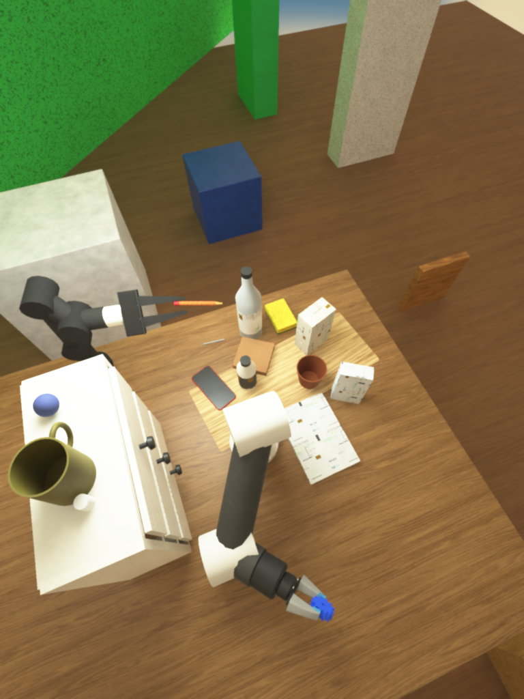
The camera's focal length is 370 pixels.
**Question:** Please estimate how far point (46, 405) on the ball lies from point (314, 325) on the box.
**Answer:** 68 cm

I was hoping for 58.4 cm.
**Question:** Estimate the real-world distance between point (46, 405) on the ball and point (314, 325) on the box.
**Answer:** 68 cm

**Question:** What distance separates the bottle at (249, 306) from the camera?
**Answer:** 105.3 cm

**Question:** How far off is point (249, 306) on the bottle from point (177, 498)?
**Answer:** 54.5 cm

